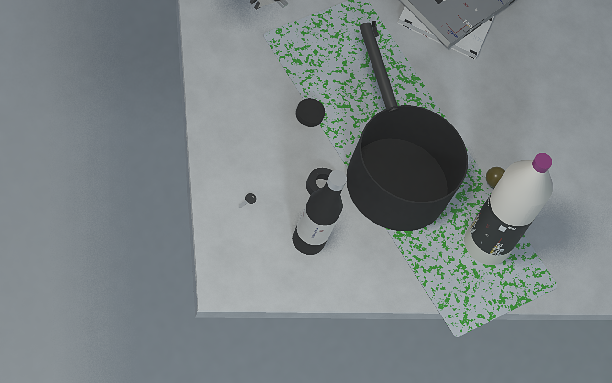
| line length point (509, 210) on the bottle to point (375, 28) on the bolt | 0.5 metres. |
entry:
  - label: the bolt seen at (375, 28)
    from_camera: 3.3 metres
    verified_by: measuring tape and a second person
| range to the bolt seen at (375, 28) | 3.3 metres. |
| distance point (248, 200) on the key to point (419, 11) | 0.5 metres. |
